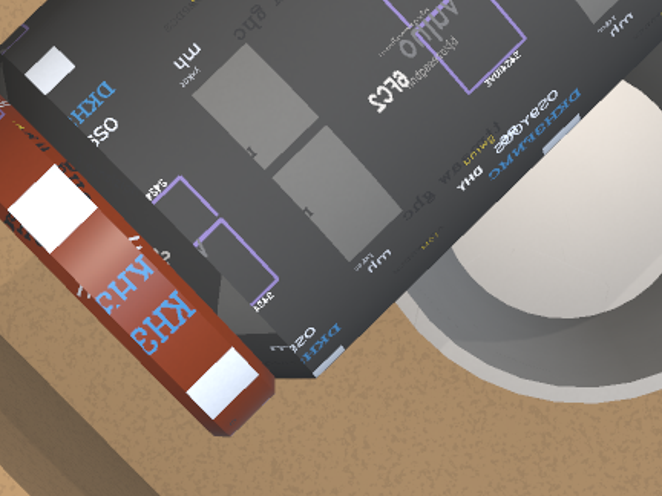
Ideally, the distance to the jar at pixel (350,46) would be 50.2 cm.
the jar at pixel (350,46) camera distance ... 57.1 cm.
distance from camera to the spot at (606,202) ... 73.1 cm.
